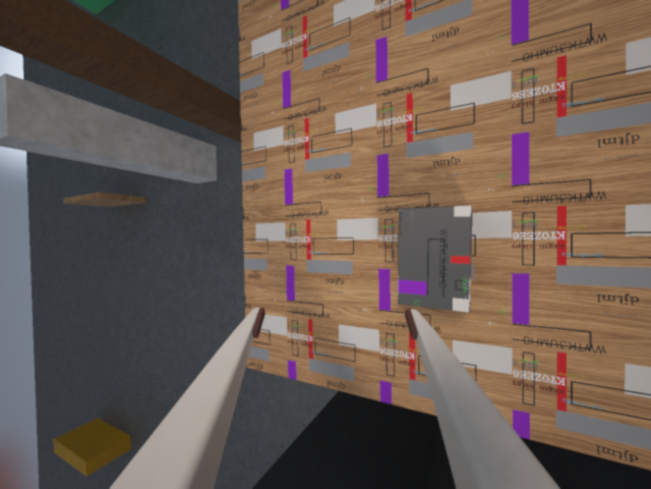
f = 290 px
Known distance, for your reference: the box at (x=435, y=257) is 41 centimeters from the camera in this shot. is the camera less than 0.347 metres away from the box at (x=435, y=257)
No.
